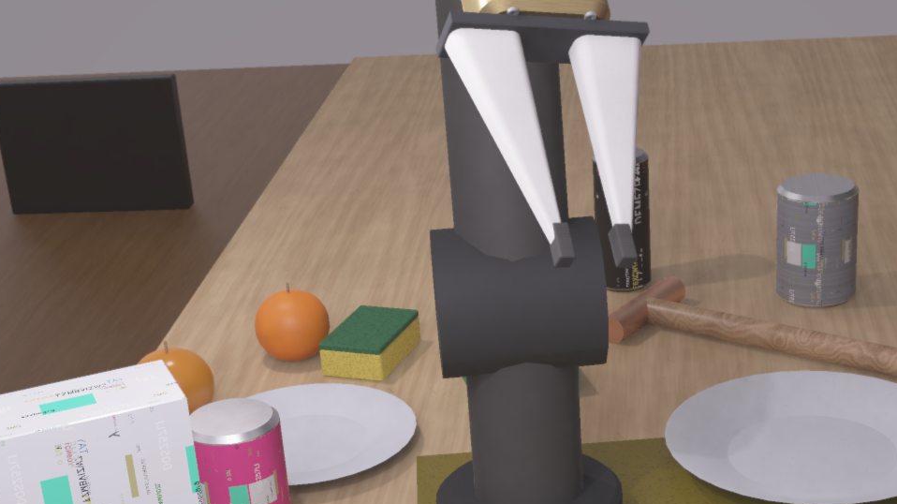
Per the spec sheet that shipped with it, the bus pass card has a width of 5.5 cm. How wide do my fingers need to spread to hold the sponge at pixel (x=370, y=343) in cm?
That'd be about 8.5cm.
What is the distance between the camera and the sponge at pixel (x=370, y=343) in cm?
Approximately 143.4cm.
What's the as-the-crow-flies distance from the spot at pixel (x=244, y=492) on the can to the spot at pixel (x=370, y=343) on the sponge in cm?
~35.9cm
